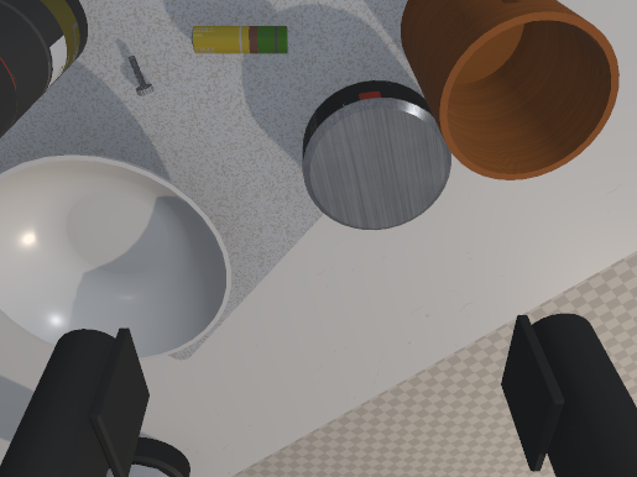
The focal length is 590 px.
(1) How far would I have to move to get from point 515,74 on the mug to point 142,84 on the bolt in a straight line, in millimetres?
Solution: 204mm.
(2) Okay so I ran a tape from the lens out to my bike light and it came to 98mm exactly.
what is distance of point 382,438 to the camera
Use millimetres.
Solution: 1564mm.
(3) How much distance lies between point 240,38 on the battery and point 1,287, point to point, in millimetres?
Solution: 222mm.
